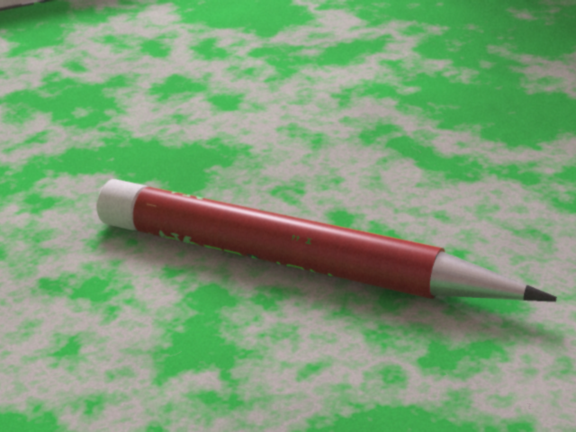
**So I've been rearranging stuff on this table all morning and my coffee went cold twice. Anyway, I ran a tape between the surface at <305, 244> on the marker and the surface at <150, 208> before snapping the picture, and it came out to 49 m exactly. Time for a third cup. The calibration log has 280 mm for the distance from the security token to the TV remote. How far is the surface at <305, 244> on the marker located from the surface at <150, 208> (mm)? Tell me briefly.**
49 m can't be right. It looks like about 49 mm.

